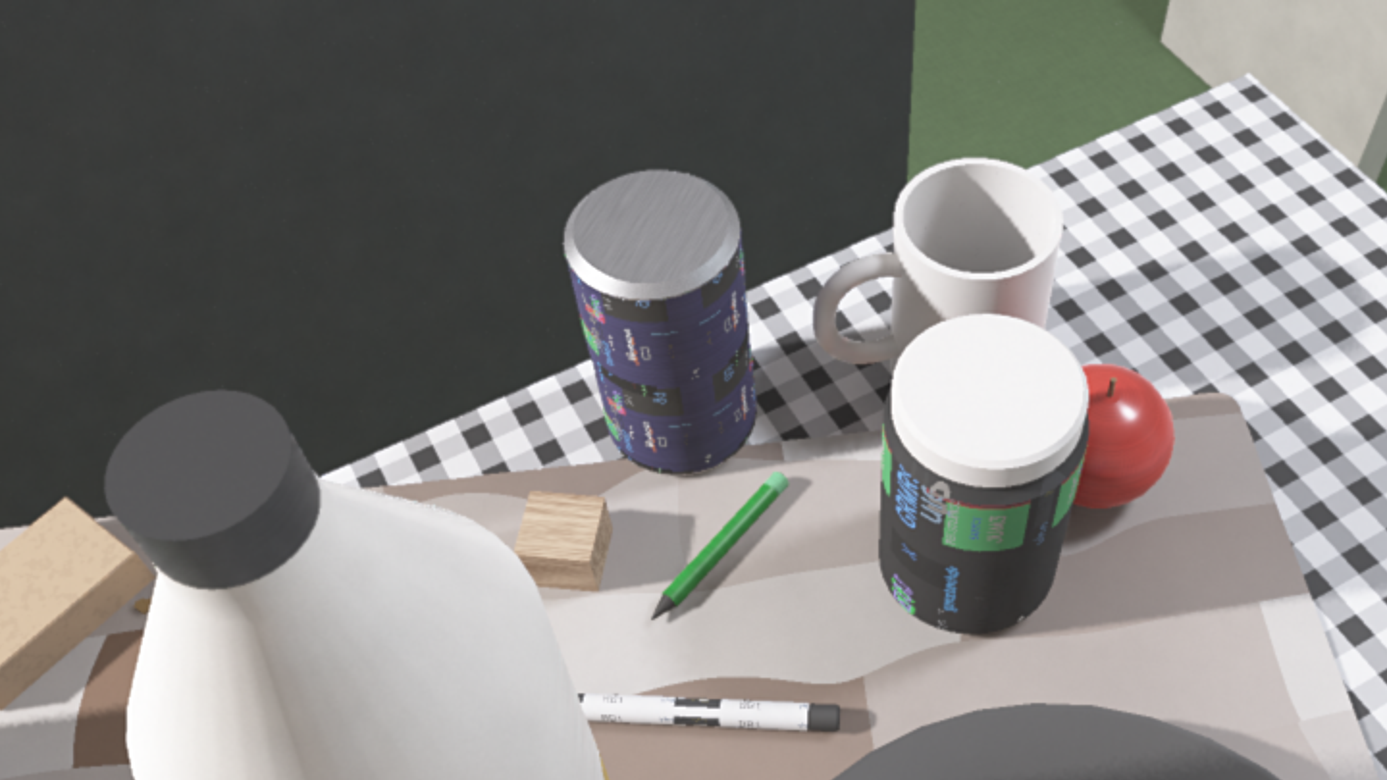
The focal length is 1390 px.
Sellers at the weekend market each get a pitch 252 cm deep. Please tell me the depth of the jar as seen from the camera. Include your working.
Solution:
Actual size ≈ 6.9 cm
Opposite edges: (881, 470), (1077, 477)
Size in the image = √((1077 − 881)² + (477 − 470)²) = 196 px
Distance = focal length × actual size ÷ size in the image = 1390 × 6.9 ÷ 196 = 48.9 cm
